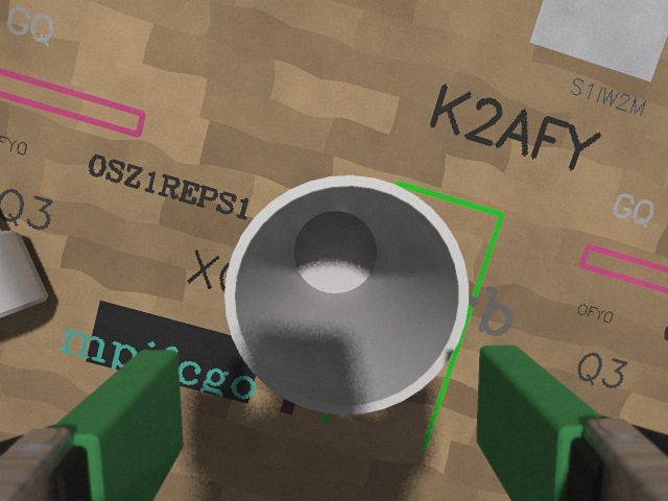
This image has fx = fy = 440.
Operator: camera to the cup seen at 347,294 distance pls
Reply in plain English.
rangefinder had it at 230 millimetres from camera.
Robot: The range from the camera to the cup seen at 347,294 is 230 millimetres.
